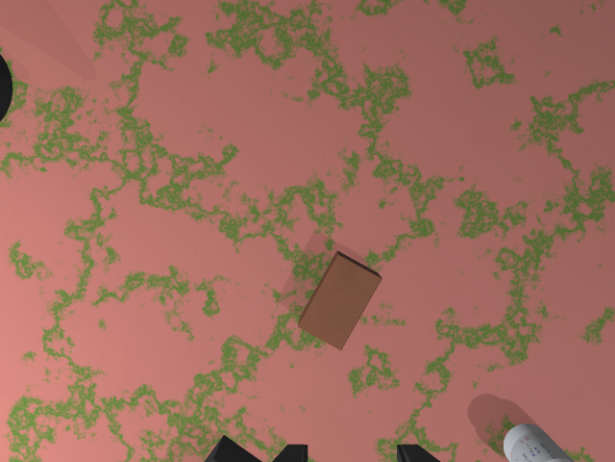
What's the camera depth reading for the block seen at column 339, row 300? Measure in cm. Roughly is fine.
34 centimeters
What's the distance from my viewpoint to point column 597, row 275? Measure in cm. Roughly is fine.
36 centimeters
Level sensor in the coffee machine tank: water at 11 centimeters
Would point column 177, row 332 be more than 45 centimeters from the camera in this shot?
nope
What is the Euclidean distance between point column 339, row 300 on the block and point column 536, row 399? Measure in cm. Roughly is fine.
21 centimeters
